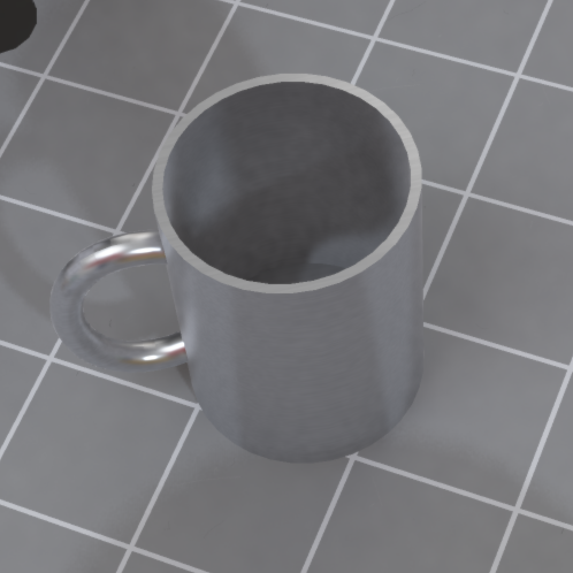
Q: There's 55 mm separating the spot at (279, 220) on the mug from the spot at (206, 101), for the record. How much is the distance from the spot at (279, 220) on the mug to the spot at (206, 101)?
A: Straight line: 55 mm.
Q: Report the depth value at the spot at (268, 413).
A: It's 456 mm away.
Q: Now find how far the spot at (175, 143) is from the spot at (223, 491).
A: I get 91 mm.
